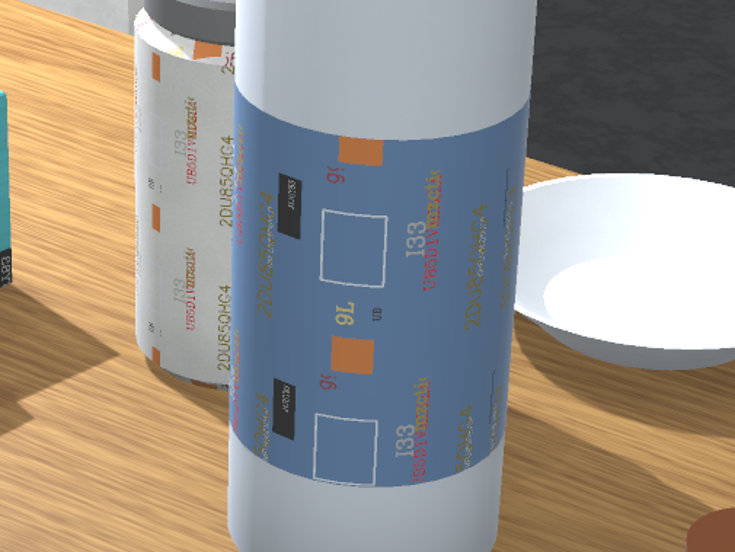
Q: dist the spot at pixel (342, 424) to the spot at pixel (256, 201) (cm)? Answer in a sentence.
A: As the crow flies, the spot at pixel (342, 424) to the spot at pixel (256, 201) is 7.2 cm.
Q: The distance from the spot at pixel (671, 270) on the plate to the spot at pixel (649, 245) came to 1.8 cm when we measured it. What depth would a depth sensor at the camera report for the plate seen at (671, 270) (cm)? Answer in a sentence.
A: The camera sees the plate seen at (671, 270) at a depth of 103.4 cm.
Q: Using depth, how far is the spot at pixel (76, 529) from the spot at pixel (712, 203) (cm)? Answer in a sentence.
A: A string stretched from the spot at pixel (76, 529) to the spot at pixel (712, 203) would measure 32.5 cm.
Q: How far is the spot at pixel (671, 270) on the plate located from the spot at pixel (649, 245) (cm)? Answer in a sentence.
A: Between the spot at pixel (671, 270) on the plate and the spot at pixel (649, 245), the distance is 1.8 cm.
